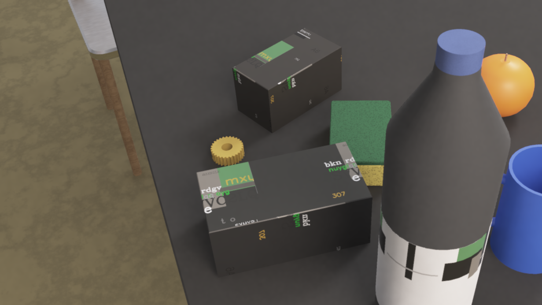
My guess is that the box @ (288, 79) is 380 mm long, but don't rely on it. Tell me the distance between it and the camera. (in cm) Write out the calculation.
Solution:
True span ≈ 15.8 cm
Edge pixels: (237, 108), (341, 51)
Apparent span = sqrt((341 - 237)^2 + (108 - 51)^2) = 119 px
Focal length ≈ 640 px
Depth = focal length * true span / apparent span = 640 * 15.8 / 119 = 85.0 cm
